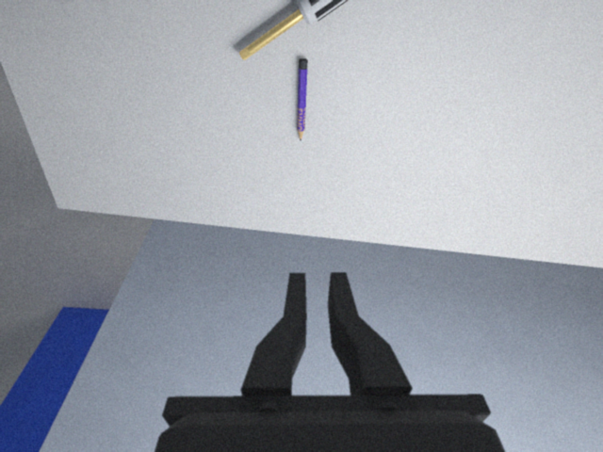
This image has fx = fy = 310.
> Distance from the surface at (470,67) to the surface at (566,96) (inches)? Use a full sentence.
The Euclidean distance from the surface at (566,96) to the surface at (470,67) measures 5.1 inches.
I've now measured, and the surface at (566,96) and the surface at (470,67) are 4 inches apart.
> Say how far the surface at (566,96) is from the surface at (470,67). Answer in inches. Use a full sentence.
The surface at (566,96) and the surface at (470,67) are 4 inches apart.
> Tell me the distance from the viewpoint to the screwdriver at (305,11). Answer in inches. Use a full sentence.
Relative to the camera, the screwdriver at (305,11) sits at a depth of 8.4 inches.
